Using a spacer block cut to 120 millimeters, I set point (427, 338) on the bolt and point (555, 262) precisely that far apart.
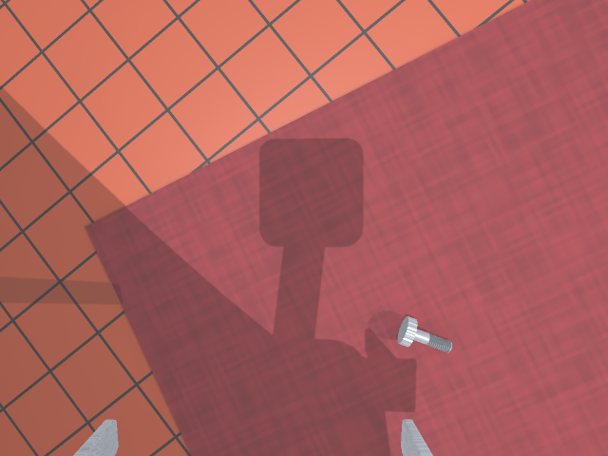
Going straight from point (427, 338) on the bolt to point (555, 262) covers 120 millimeters.
